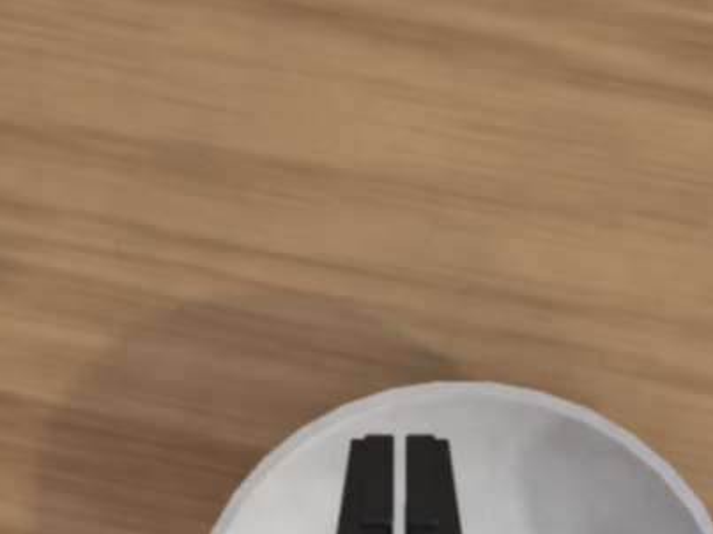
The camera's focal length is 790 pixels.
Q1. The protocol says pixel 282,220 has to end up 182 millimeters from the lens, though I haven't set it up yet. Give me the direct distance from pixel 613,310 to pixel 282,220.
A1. approx. 88 millimeters

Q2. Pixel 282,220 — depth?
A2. approx. 205 millimeters

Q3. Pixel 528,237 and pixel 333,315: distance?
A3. approx. 54 millimeters

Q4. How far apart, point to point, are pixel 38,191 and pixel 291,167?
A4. approx. 67 millimeters

